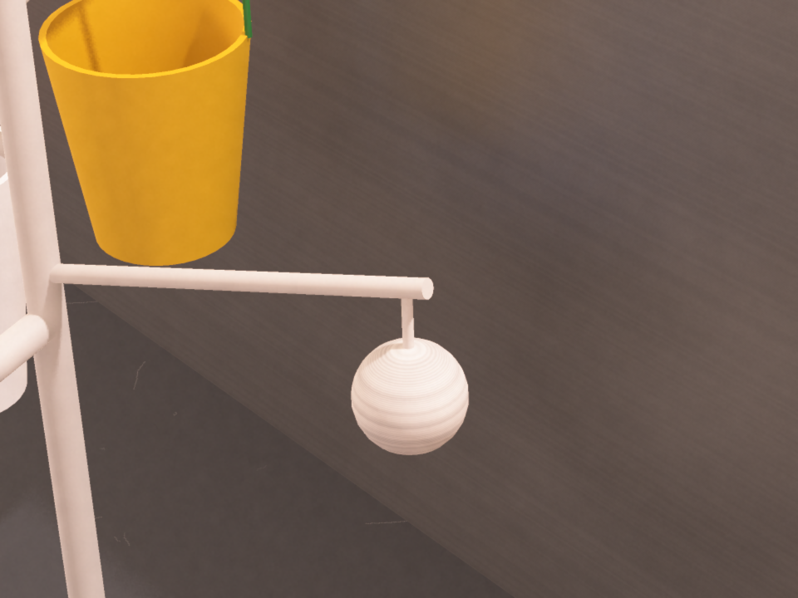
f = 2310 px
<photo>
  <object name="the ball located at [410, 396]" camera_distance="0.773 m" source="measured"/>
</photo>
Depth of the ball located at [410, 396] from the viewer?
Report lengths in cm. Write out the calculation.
Depth = 77.3 cm (from the question)
No estimate is needed, so the answer is 77.3 cm.
